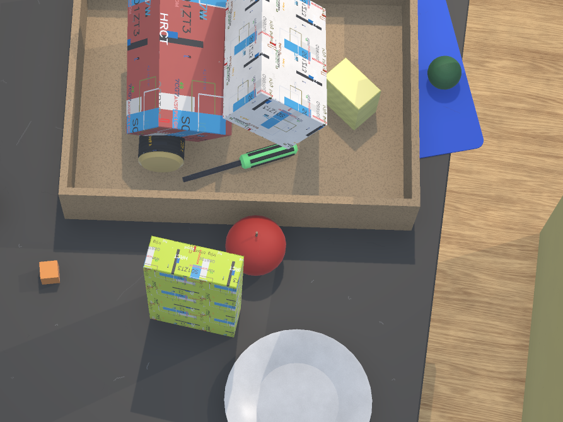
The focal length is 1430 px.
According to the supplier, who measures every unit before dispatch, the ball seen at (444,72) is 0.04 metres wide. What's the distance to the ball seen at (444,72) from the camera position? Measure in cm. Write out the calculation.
Actual size = 4.0 cm (as stated)
Edge pixels: (427, 72), (461, 72)
Size in the image = 461 - 427 = 34 px
Depth = focal length * actual size / size in the image = 1430 * 4.0 / 34 = 168.2 cm
